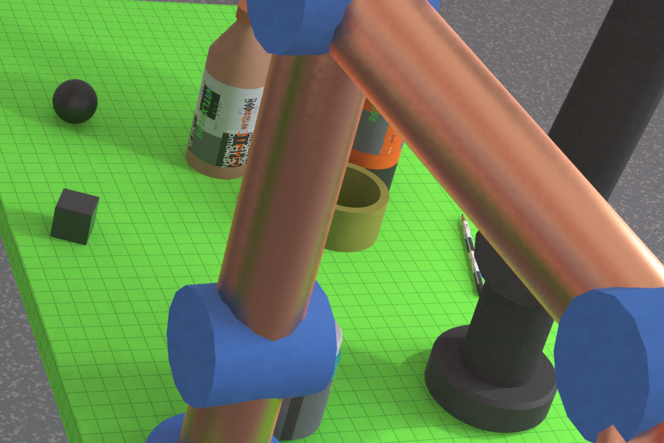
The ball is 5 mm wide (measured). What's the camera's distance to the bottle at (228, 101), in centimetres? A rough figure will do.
172 centimeters

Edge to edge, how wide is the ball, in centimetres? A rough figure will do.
It looks closer to 5 centimeters, so I'd double-check that 5 mm.

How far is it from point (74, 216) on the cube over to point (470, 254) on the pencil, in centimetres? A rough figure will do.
41 centimeters

